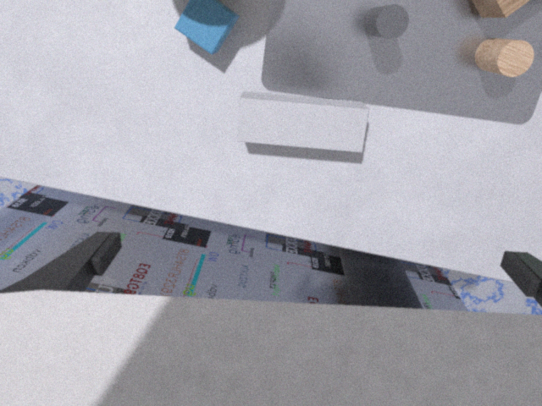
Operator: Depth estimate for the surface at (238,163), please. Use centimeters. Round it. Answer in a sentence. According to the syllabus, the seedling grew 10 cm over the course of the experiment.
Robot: The surface at (238,163) sits 40 cm from the camera.
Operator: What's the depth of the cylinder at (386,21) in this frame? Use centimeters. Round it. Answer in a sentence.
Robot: Along the camera's viewing axis, the cylinder at (386,21) is 29 cm out.
